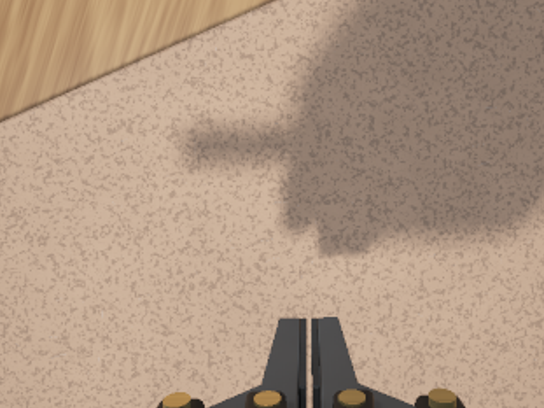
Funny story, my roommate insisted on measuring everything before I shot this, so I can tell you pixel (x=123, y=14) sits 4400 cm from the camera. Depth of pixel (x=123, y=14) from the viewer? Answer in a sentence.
That 4400 cm doesn't fit this picture. I'd estimate 19.2 cm.

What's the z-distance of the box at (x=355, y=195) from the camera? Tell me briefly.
18 cm from the camera.

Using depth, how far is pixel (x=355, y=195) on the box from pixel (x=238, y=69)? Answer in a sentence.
It comes to 5.5 cm.

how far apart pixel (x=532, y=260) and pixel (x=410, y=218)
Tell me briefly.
Estimated: 4.3 cm.

